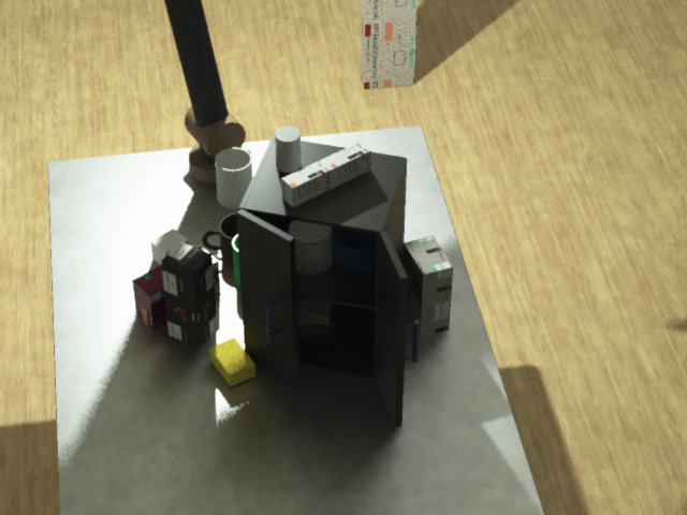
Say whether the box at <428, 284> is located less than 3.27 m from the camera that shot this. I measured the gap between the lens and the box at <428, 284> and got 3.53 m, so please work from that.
No.
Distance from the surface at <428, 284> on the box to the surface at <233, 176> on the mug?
It comes to 0.65 m.
